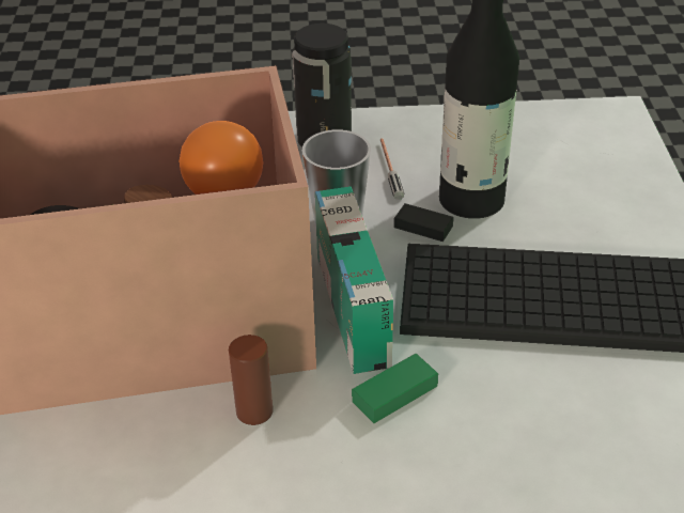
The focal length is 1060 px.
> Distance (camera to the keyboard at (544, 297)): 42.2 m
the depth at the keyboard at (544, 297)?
That 42.2 m doesn't fit this picture. I'd estimate 42.2 in.
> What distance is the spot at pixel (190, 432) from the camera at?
38.1 in.
